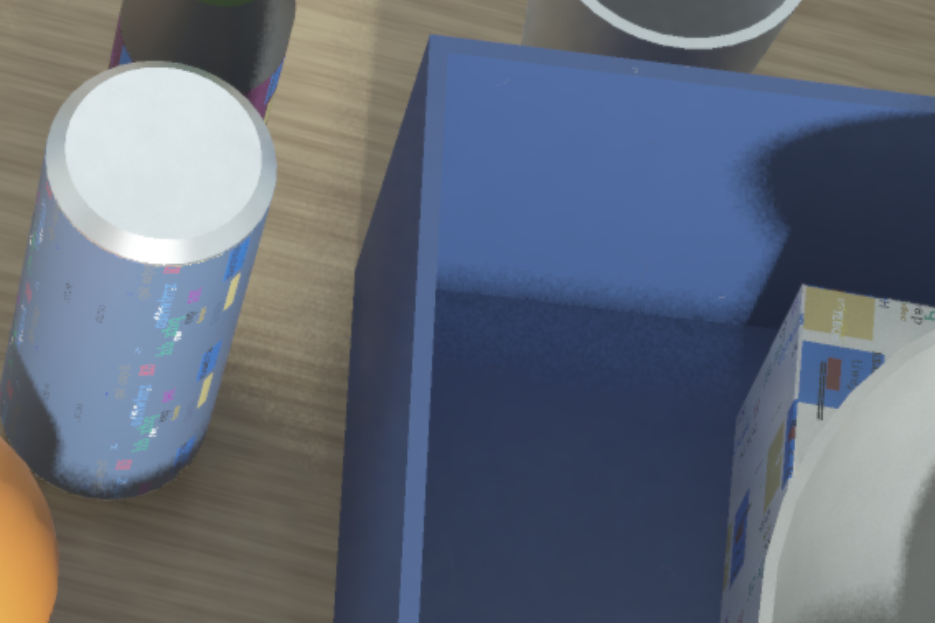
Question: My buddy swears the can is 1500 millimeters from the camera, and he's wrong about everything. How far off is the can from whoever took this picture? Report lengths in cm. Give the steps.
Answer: Physical span ≈ 5.2 cm
Opposite edges: (25, 251), (239, 310)
Apparent span = sqrt((239 - 25)^2 + (310 - 251)^2) = 222 px
Focal length ≈ 4720 px
Depth = focal length * physical span / apparent span = 4720 * 5.2 / 222 = 110.6 cm
